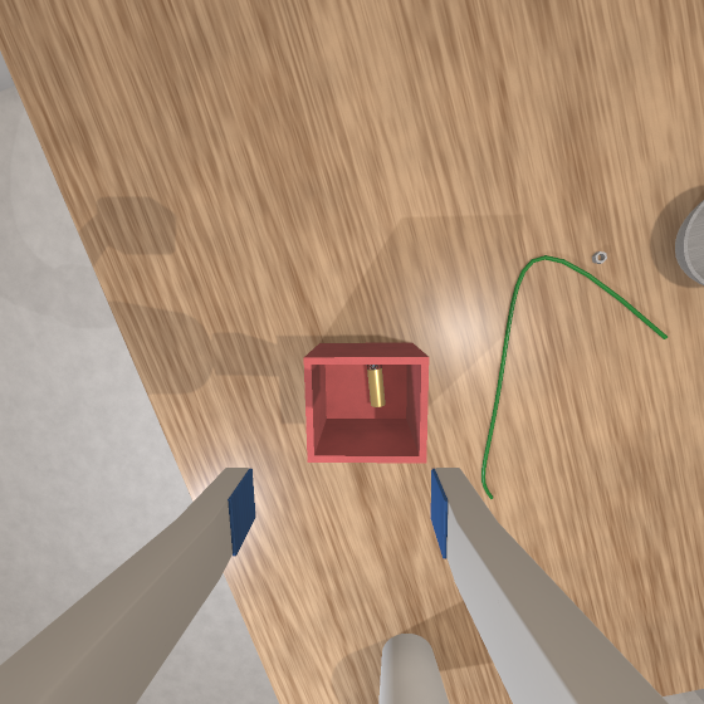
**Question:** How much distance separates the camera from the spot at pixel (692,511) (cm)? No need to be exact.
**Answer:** 33cm

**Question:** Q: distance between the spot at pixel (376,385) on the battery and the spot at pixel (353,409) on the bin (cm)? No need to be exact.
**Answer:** 4cm

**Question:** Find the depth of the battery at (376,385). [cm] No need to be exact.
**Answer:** 30cm

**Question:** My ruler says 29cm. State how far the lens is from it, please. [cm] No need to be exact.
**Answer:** 29cm

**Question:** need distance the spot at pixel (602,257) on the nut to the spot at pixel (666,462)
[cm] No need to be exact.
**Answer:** 21cm

